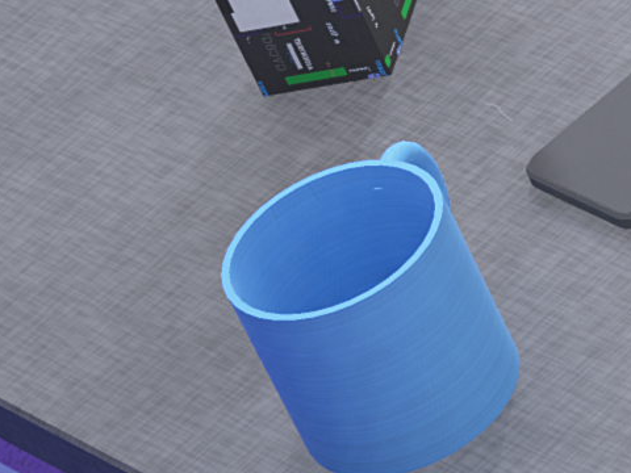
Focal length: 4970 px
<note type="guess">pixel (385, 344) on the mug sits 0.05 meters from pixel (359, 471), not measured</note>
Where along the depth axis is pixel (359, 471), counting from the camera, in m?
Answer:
1.84
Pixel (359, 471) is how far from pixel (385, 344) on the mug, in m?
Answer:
0.06
